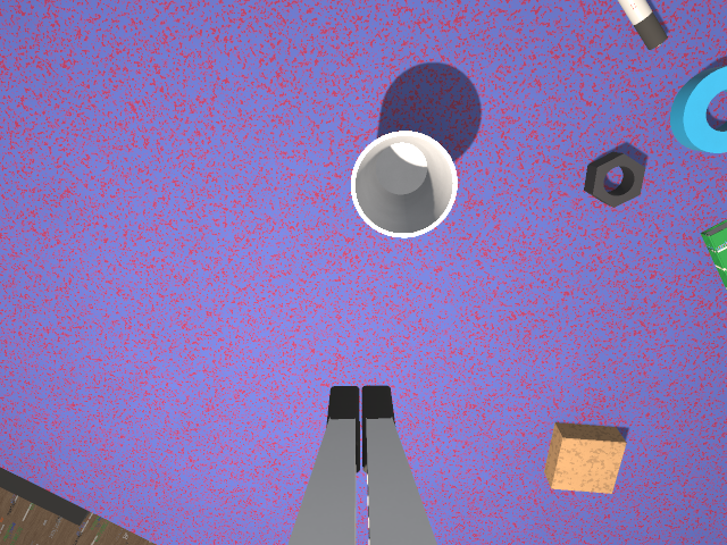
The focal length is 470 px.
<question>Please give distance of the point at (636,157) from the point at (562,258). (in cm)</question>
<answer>approx. 10.4 cm</answer>
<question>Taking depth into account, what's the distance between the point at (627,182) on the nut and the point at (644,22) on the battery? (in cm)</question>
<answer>approx. 12.1 cm</answer>
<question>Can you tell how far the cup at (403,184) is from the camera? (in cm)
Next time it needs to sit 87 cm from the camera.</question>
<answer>approx. 41.3 cm</answer>
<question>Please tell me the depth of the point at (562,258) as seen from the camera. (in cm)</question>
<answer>approx. 43.1 cm</answer>
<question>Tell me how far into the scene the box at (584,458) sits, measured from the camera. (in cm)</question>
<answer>approx. 47.1 cm</answer>
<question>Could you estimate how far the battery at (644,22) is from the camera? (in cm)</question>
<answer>approx. 35.2 cm</answer>
